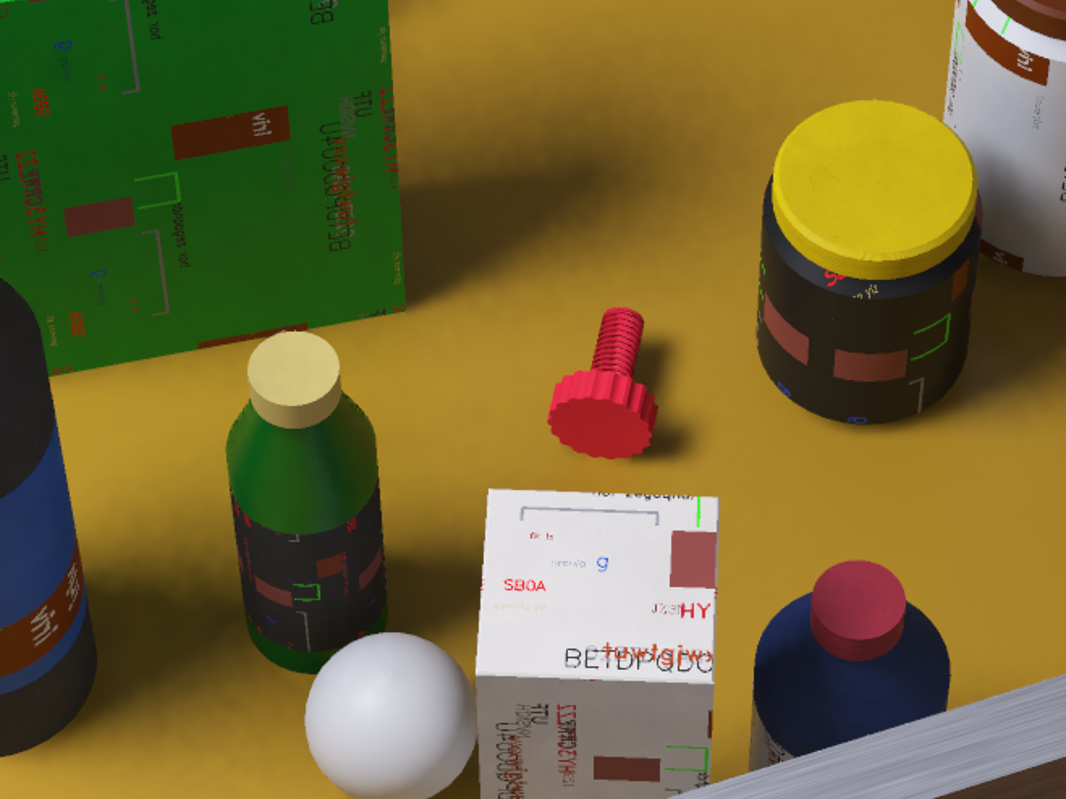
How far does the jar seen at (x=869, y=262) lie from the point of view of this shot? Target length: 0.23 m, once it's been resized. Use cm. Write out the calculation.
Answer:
Real span ~ 12.0 cm
Edge pixels: (849, 423), (885, 101)
Span in pixels = sqrt((885 - 849)**2 + (423 - 101)**2) = 324 px
Focal length ~ 4380 px
Depth = focal length * real span / span in pixels = 4380 * 12.0 / 324 = 162.2 cm
